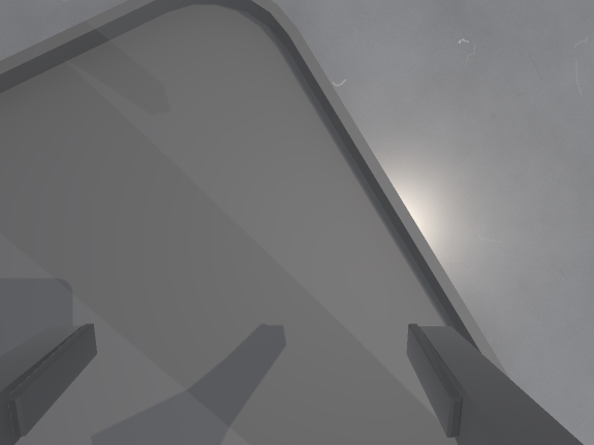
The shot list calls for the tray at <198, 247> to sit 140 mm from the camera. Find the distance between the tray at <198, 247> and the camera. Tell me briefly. Close to 167 mm.
